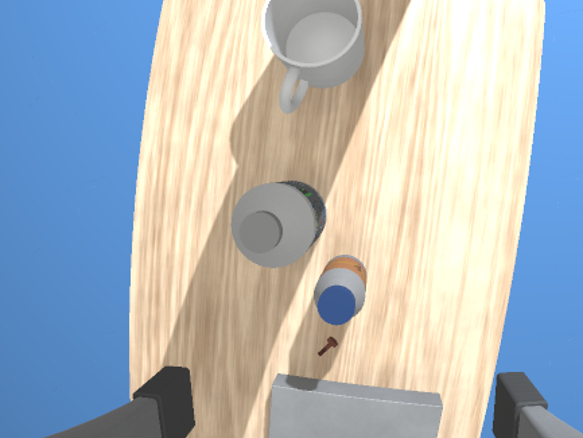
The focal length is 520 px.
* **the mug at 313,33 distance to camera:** 0.501 m
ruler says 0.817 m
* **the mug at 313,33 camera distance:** 0.817 m
